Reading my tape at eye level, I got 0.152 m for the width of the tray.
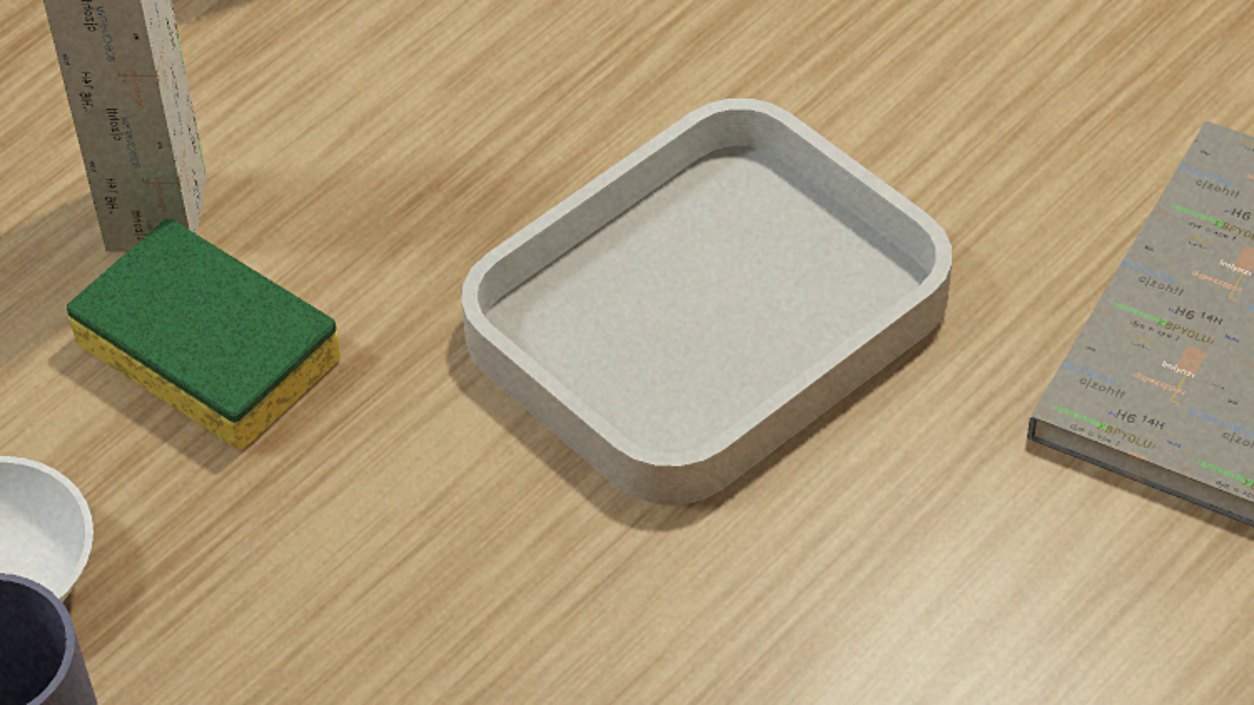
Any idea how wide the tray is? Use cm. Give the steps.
Actual size ≈ 15.2 cm, as given
There's nothing to calculate: the width is 15.2 cm.
